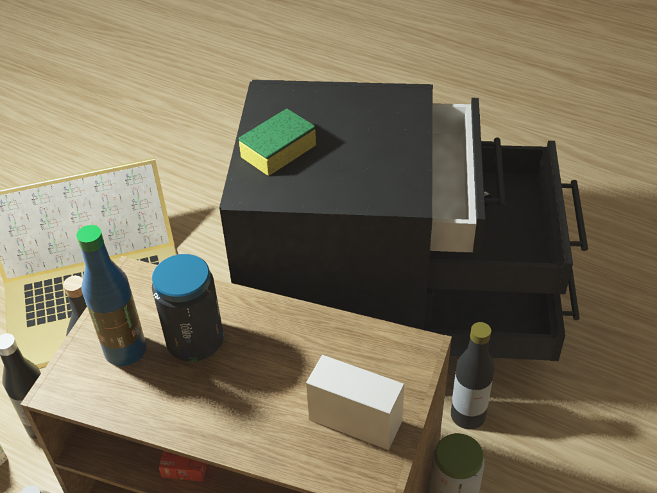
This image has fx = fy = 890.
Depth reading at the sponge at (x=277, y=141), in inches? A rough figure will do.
51
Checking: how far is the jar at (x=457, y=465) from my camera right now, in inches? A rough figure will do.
51
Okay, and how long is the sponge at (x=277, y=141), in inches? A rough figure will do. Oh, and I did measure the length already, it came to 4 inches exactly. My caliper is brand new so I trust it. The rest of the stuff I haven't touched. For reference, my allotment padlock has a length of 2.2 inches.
4
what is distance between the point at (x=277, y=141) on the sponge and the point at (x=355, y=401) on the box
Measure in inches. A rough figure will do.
16
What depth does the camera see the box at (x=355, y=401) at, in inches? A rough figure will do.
40
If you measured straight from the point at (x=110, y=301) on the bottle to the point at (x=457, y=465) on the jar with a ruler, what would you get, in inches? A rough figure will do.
20
